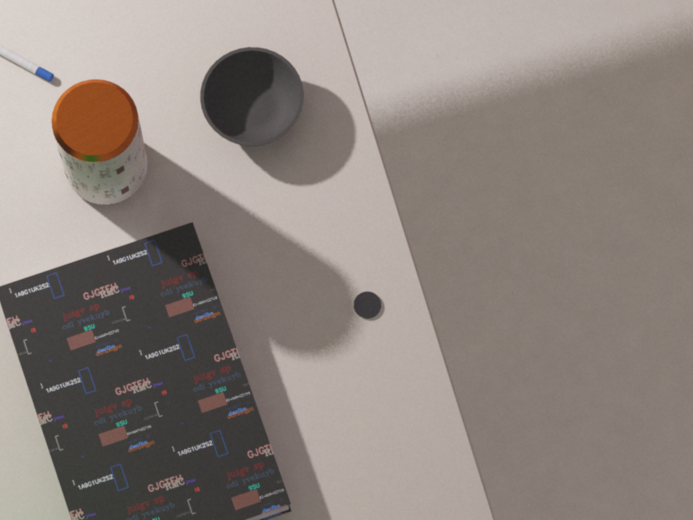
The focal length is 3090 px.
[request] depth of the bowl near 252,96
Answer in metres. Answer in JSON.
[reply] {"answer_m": 2.47}
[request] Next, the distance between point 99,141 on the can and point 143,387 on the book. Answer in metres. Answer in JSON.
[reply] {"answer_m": 0.19}
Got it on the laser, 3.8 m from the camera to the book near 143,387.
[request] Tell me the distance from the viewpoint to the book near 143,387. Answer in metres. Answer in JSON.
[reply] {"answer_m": 3.8}
